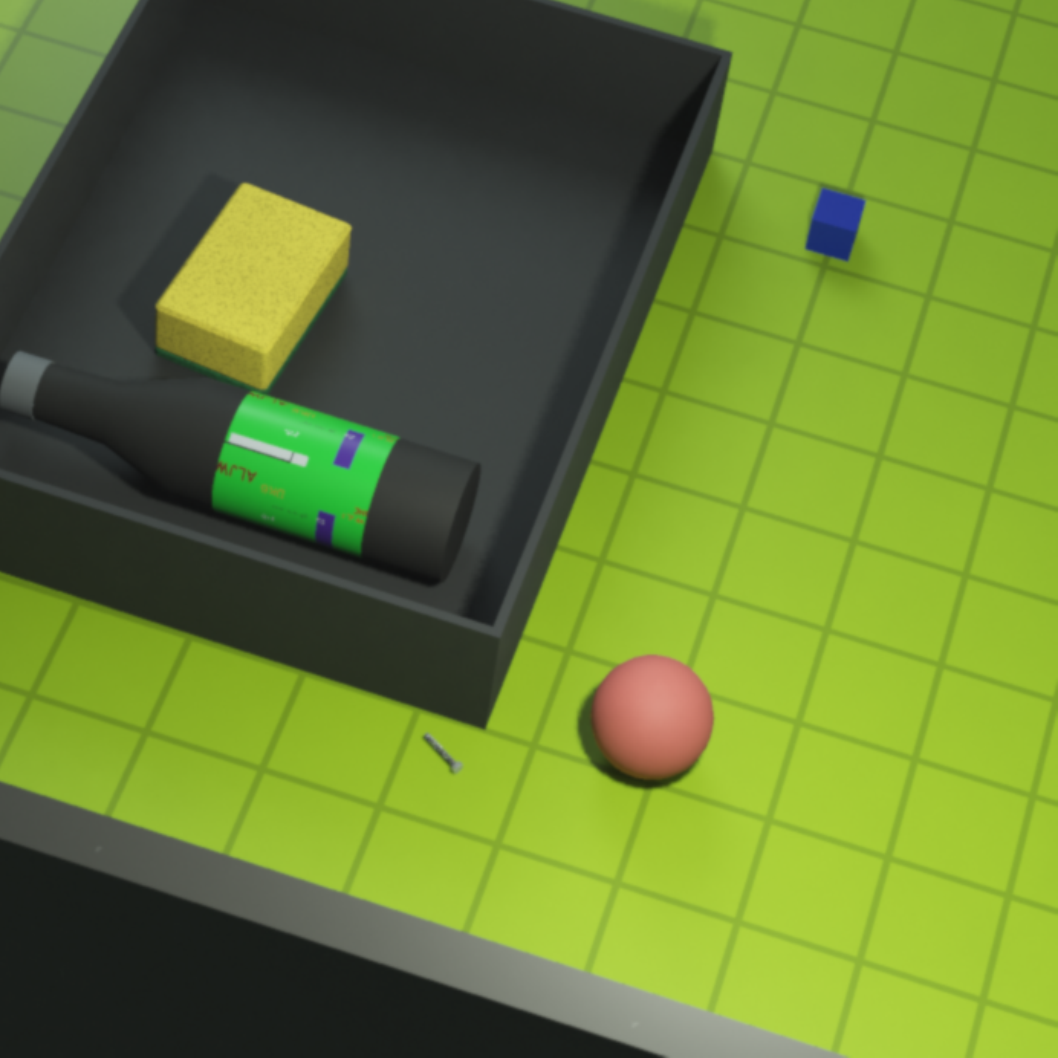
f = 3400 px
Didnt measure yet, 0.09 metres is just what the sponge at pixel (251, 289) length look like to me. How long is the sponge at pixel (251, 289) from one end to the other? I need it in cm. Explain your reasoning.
Distance: about 171.5 cm
Opposite edges: (197, 372), (305, 207)
Size in pixels = sqrt((305 - 197)^2 + (372 - 207)^2) = 197 px
Actual size = distance * size in pixels / focal length = 171.5 * 197 / 3400 = 9.9 cm
